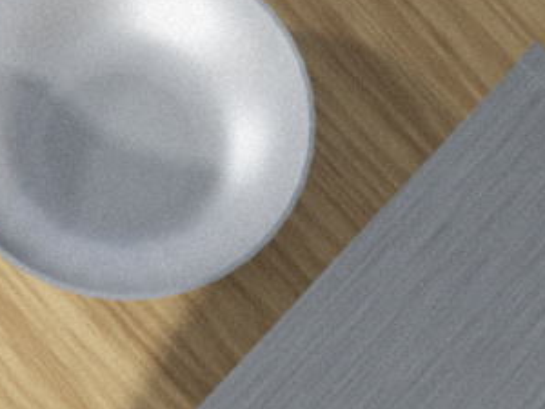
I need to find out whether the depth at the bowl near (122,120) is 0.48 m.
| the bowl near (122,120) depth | 1.045 m |
